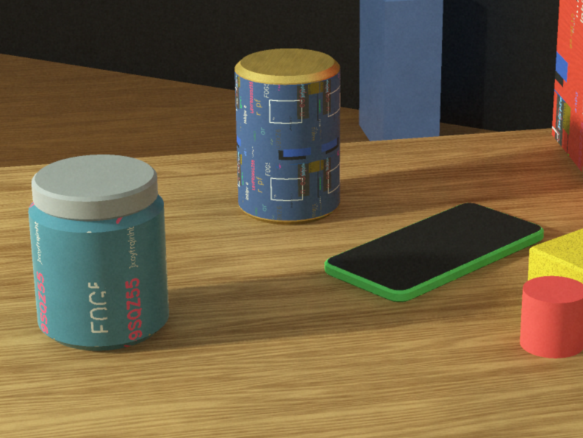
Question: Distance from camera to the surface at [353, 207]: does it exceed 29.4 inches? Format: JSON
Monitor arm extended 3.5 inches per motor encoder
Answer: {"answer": true}

